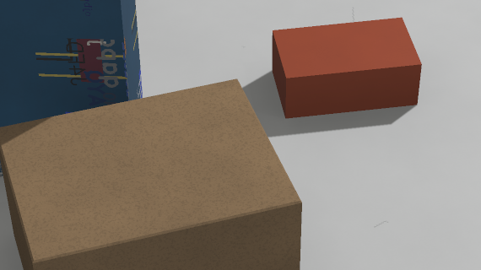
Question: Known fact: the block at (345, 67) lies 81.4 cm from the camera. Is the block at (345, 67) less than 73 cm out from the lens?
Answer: no

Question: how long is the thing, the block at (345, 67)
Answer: 9.5 cm

